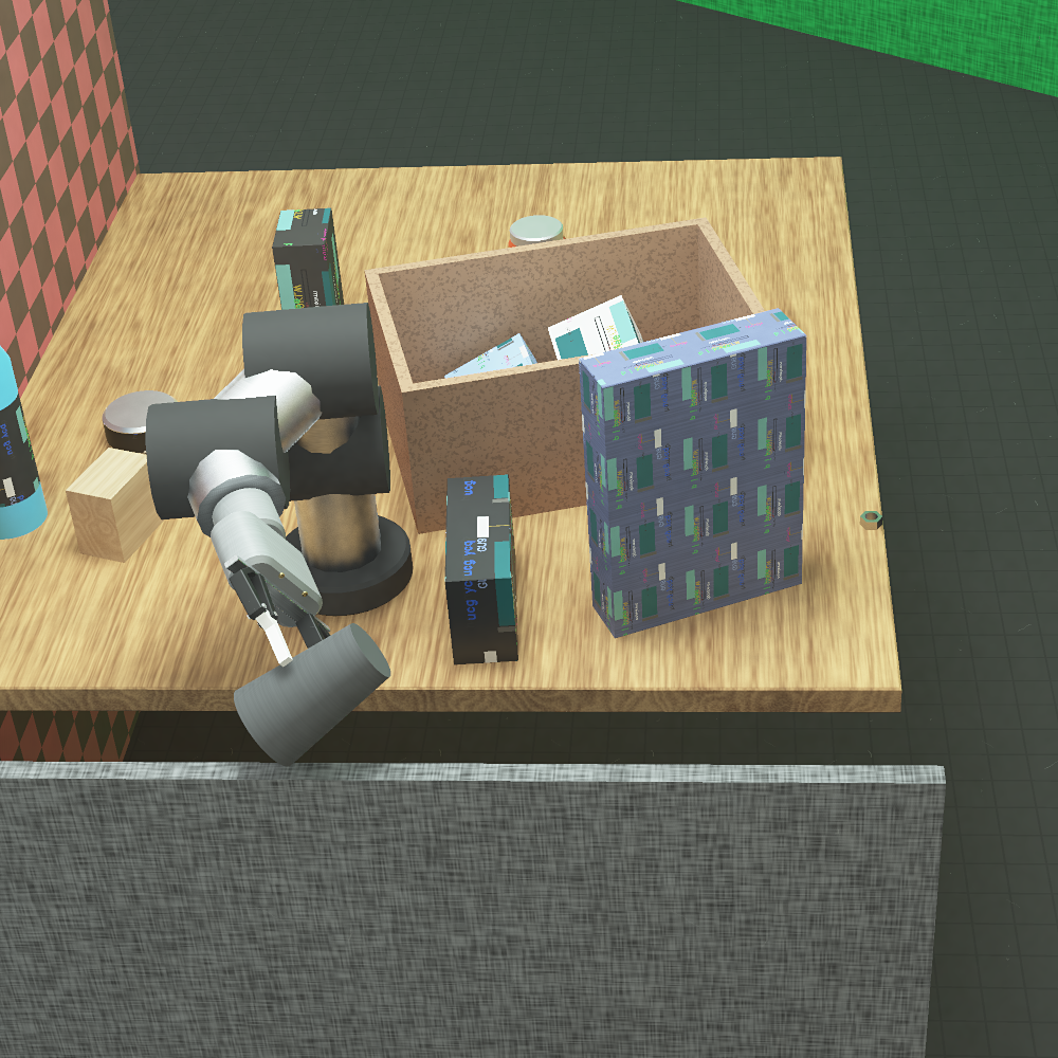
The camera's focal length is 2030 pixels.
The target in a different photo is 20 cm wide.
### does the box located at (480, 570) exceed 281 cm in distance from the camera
No.

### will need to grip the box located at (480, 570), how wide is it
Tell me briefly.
The width of the box located at (480, 570) is 6 cm.

